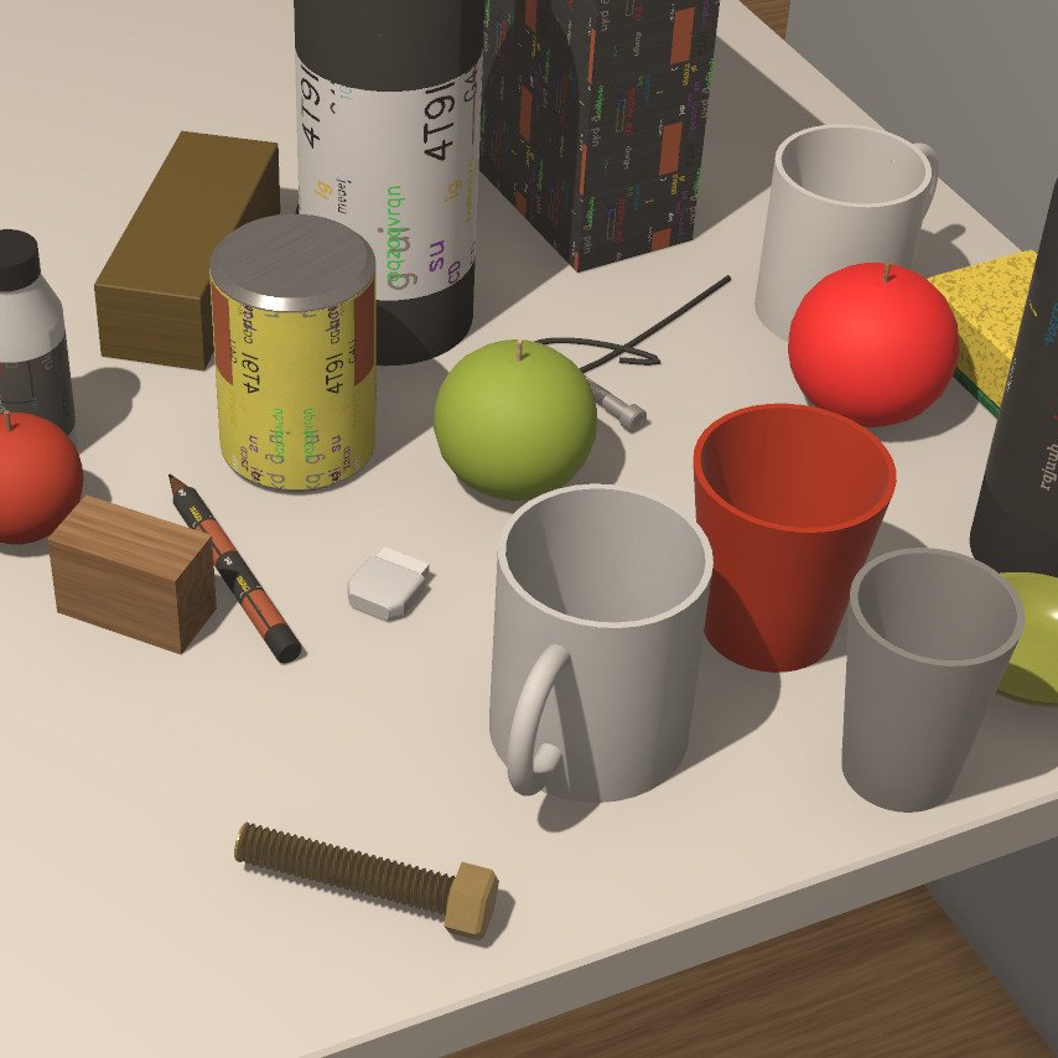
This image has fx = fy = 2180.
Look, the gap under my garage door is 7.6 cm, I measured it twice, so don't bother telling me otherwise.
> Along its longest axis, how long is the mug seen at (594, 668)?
about 12.7 cm
